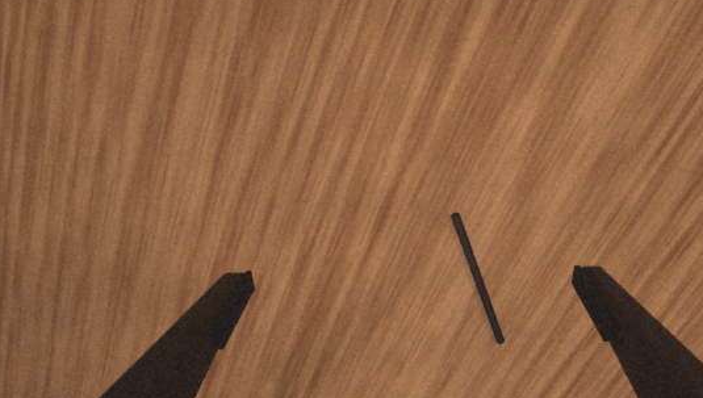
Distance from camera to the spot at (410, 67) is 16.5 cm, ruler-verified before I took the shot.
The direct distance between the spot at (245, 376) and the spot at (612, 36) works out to 22.5 cm.
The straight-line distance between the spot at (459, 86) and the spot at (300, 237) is 9.3 cm.
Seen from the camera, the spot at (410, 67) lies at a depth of 16.5 cm.
